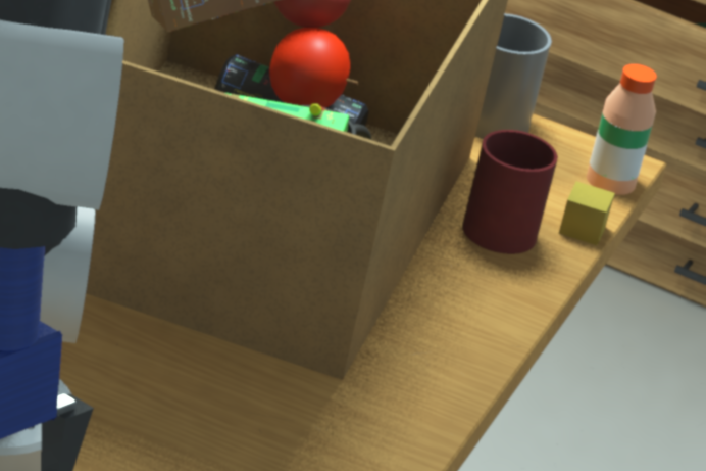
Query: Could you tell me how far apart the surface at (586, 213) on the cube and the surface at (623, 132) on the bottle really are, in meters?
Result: 0.1 meters.
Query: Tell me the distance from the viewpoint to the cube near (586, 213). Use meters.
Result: 2.85 meters.
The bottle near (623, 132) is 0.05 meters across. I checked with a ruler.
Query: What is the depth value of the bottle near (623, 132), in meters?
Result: 3.19 meters.
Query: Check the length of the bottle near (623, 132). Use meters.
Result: 0.13 meters.
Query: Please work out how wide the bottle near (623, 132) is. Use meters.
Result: 0.05 meters.
